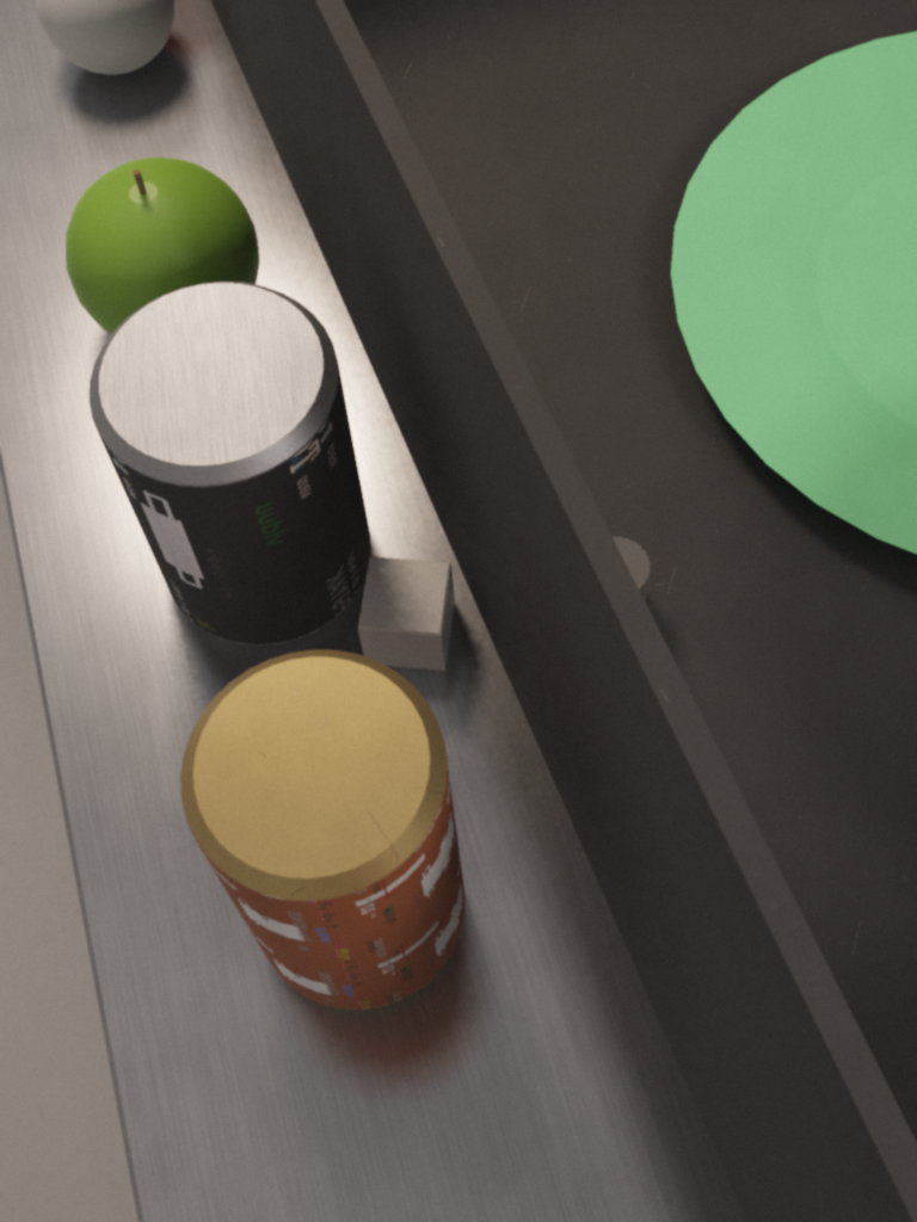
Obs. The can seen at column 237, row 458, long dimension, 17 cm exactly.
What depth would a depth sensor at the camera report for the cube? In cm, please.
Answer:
66.1 cm
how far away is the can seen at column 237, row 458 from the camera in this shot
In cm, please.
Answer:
56.8 cm
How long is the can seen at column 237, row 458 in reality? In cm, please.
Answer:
17 cm
